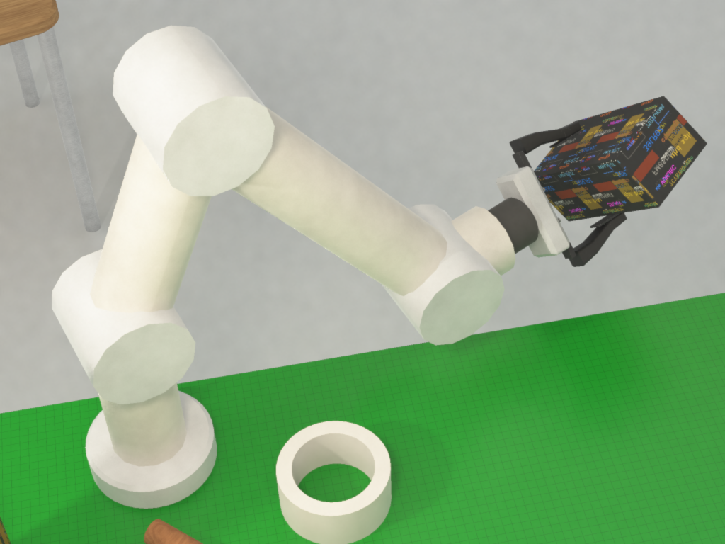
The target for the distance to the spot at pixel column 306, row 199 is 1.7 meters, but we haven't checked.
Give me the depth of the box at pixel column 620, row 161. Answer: The camera is 1.284 meters from the box at pixel column 620, row 161.
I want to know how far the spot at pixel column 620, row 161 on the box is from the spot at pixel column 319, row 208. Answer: About 0.32 meters, straight-line.
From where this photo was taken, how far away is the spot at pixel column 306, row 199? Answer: About 1.121 meters from the camera.
